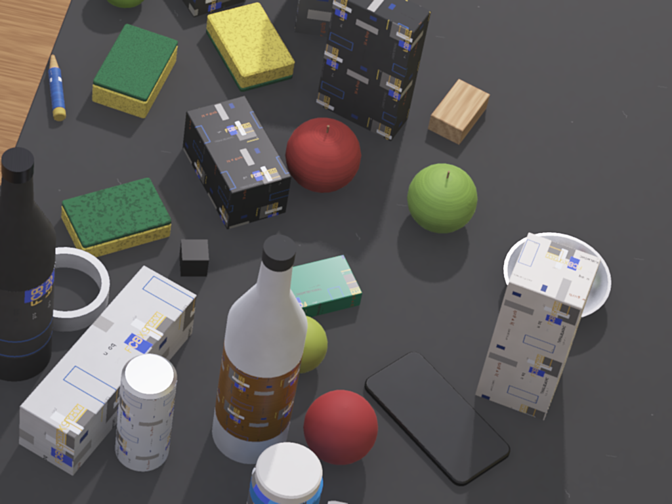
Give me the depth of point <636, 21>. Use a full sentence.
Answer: The range from the camera to point <636, 21> is 2.73m.
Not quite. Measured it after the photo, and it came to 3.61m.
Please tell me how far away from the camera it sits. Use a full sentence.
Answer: In camera coordinates, point <636, 21> has a depth of 3.61m.
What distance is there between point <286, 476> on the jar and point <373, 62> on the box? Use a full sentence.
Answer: Taking depth into account, point <286, 476> on the jar and point <373, 62> on the box are 0.73m apart.
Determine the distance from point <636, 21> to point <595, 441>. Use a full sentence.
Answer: A string stretched from point <636, 21> to point <595, 441> would measure 0.82m.
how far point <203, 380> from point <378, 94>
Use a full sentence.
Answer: The distance from point <203, 380> to point <378, 94> is 0.53m.
